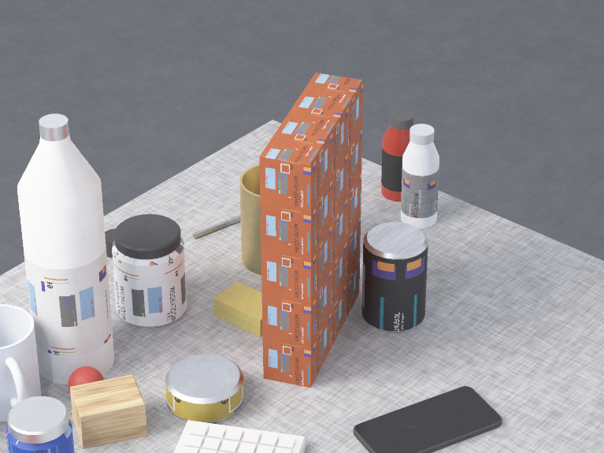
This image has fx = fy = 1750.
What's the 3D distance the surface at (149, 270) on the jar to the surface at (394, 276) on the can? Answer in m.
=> 0.28
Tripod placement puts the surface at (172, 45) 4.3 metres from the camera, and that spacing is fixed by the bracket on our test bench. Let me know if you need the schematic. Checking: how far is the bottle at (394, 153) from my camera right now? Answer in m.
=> 2.21
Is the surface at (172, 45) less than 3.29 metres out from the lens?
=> no
